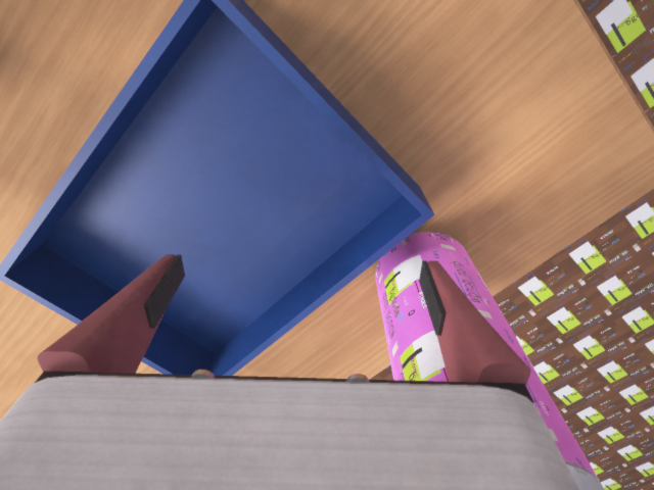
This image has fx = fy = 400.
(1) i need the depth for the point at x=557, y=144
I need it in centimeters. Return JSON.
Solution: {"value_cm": 19}
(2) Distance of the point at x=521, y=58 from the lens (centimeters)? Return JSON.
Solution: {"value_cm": 17}
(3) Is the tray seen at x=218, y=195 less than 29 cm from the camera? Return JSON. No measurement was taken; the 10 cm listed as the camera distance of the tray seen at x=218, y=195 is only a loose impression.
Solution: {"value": true}
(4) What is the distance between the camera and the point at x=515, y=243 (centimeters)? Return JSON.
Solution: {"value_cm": 22}
